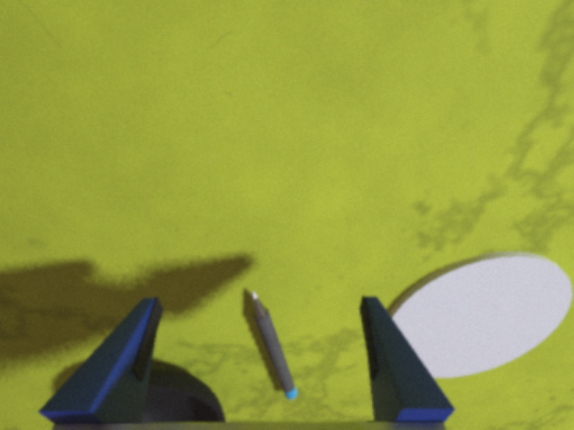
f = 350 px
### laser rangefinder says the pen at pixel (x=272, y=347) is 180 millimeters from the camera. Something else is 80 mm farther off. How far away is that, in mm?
260 mm

